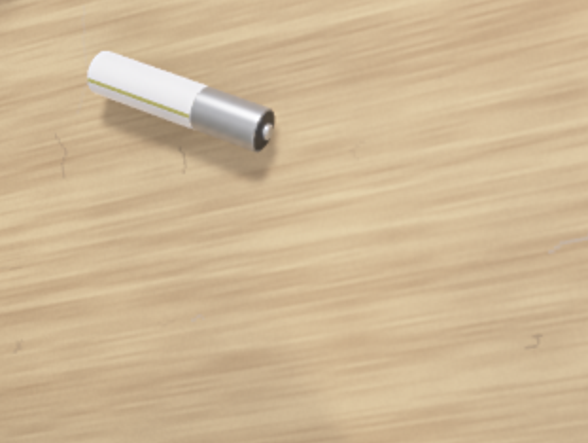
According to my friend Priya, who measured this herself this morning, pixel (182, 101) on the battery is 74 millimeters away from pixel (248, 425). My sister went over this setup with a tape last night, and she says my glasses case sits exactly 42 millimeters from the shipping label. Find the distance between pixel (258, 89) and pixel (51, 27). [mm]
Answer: It comes to 57 millimetres.
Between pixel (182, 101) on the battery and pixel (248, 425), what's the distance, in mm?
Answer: It comes to 74 millimetres.
